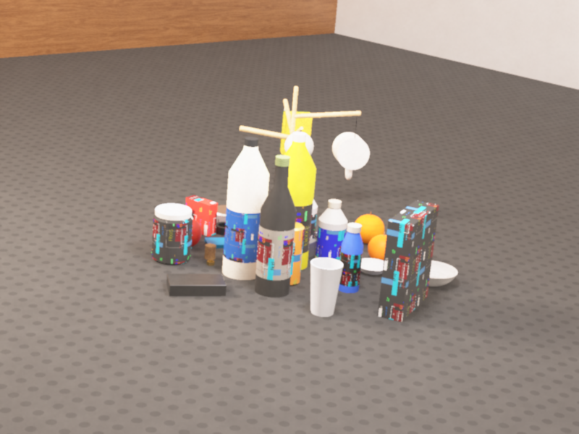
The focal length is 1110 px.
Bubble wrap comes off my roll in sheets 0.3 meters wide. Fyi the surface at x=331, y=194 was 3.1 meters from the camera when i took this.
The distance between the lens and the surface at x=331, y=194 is 3.1 meters.
